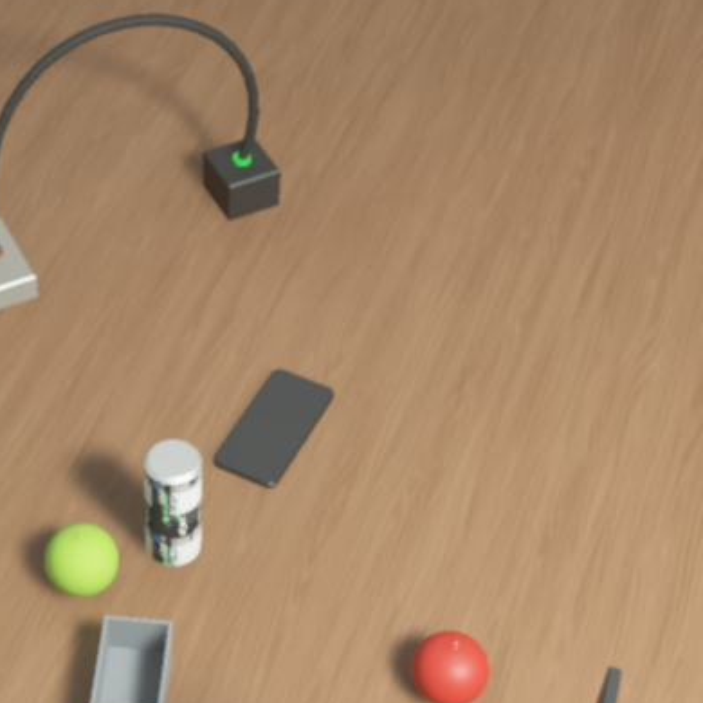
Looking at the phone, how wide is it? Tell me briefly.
0.07 m wide.
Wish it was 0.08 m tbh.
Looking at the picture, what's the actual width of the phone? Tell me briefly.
Around 0.07 m across.
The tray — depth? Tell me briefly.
Estimated at 1.55 m.
